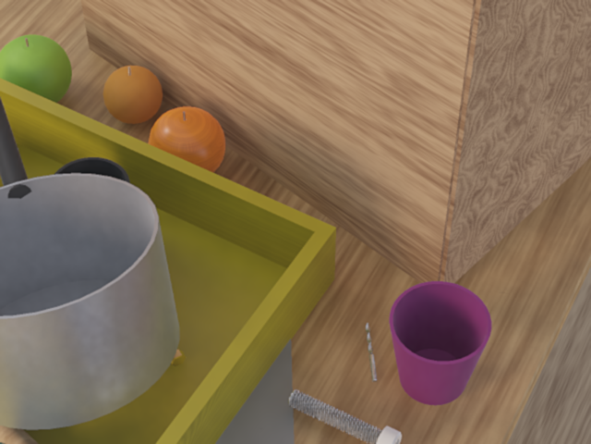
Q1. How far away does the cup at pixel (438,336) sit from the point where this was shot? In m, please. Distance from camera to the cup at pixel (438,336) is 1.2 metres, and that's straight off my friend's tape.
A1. It's 1.2 metres.

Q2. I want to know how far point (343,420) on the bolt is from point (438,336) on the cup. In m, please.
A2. I get 0.127 metres.

